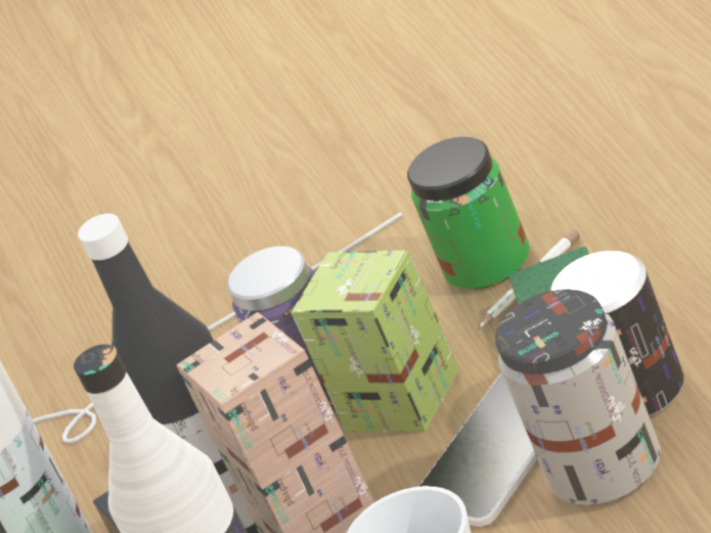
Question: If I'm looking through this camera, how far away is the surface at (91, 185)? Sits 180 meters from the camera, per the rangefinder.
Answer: Roughly 2.71 meters. The 180 meters figure must have the wrong number or unit.

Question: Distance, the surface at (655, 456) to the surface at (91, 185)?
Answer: 0.79 meters.

